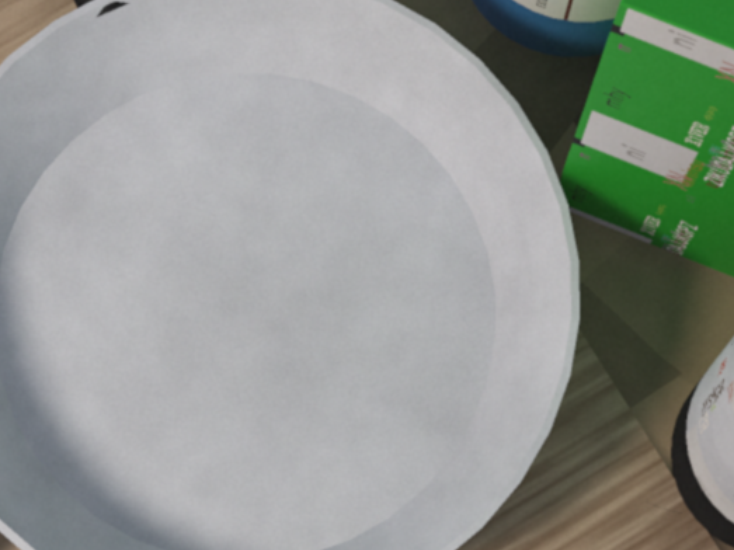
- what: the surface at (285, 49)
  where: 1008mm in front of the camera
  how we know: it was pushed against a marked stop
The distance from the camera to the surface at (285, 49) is 1008mm.
